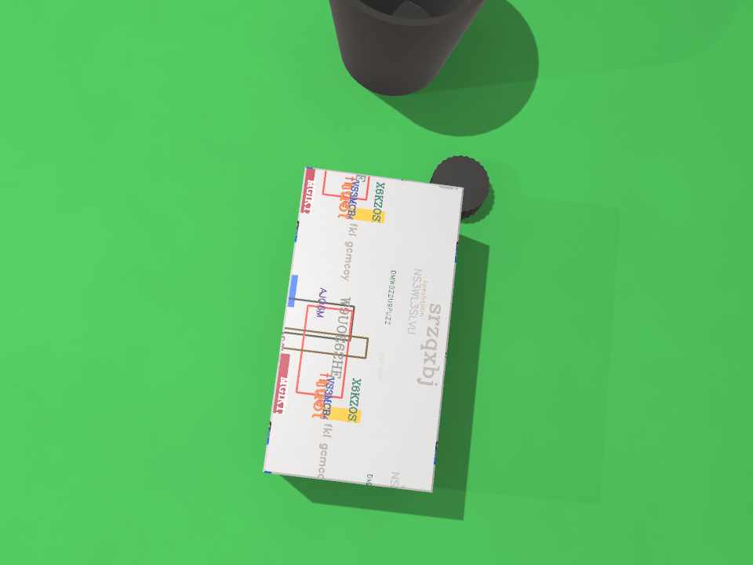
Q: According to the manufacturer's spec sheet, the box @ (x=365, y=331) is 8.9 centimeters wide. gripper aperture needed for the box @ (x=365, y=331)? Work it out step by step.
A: Actual size = 8.9 cm (as stated)
So the width is 8.9 cm.
